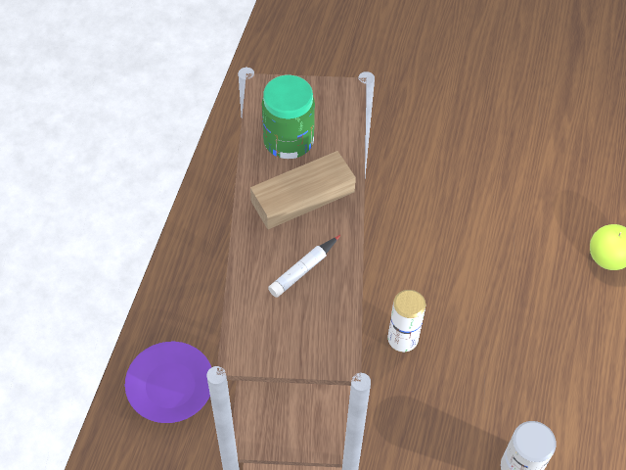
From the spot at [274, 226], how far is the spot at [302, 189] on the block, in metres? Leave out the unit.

0.06

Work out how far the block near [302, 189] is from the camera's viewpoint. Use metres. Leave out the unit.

1.28

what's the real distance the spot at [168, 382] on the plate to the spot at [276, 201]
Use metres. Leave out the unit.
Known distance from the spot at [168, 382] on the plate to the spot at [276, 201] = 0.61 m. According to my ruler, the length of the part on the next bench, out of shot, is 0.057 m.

0.61

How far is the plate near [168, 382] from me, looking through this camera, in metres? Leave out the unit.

1.76

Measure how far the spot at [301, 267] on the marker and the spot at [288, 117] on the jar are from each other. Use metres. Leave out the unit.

0.18

